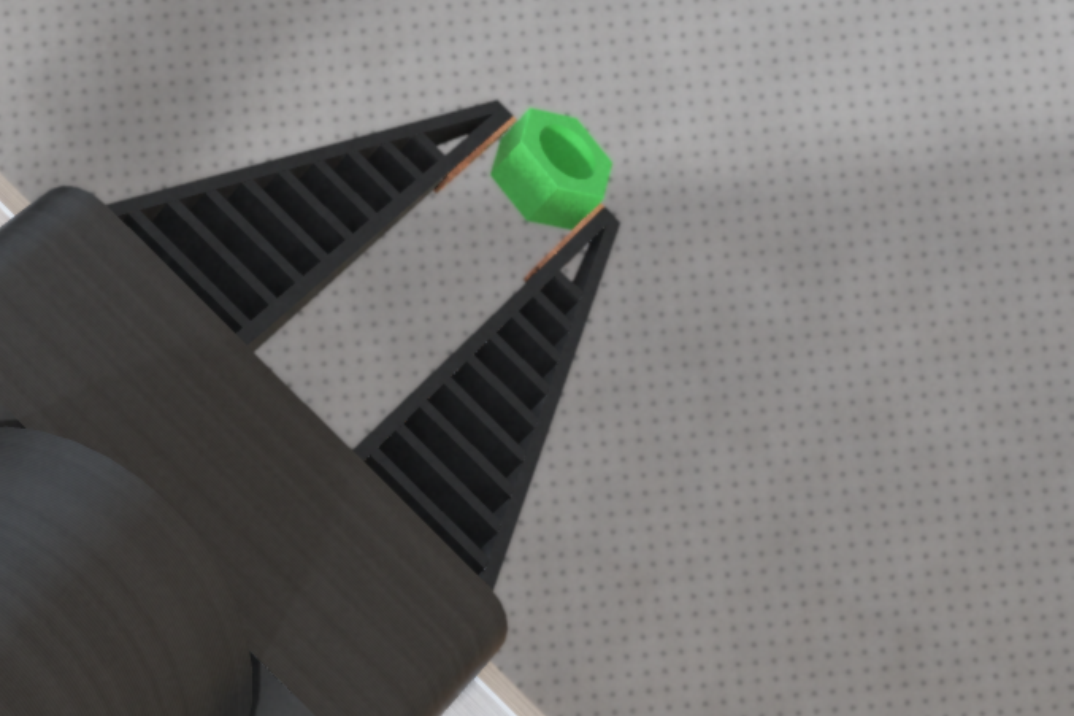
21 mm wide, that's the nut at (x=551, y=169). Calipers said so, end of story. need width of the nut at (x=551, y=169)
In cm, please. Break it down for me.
Physical size ≈ 2.1 cm (your figure)
There's nothing to calculate: the width is 2.1 cm.
